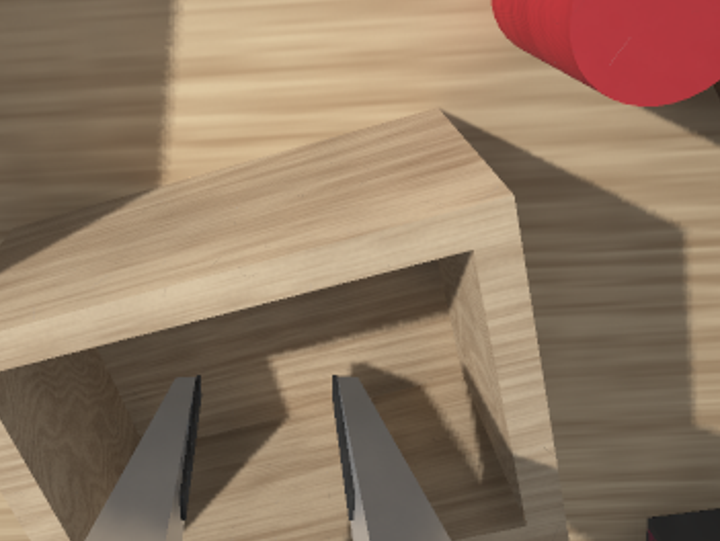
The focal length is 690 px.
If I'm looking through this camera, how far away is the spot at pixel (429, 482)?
15.2 centimeters

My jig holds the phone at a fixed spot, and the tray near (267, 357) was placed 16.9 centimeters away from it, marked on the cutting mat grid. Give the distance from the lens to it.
16.9 centimeters

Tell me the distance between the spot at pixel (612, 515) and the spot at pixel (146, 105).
17.1 centimeters

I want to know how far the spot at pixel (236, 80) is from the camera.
13.8 centimeters

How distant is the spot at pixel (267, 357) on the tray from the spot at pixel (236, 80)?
6.8 centimeters

